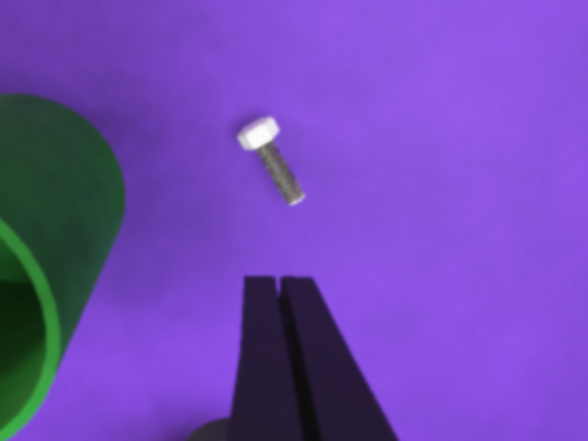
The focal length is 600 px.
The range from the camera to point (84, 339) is 10 in.
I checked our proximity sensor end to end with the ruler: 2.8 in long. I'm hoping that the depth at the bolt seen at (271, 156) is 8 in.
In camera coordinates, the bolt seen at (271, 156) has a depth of 9 in.
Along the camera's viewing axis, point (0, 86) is 8 in out.
